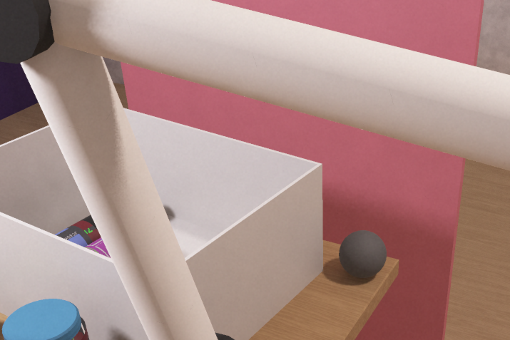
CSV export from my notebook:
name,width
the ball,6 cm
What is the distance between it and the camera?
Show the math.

True size ≈ 6.0 cm (your figure)
Endpoints: (339, 254), (386, 254)
Size in the image = 386 - 339 = 47 px
Focal length ≈ 680 px
Depth = focal length · true size / size in the image = 680 · 6.0 / 47 = 86.8 cm
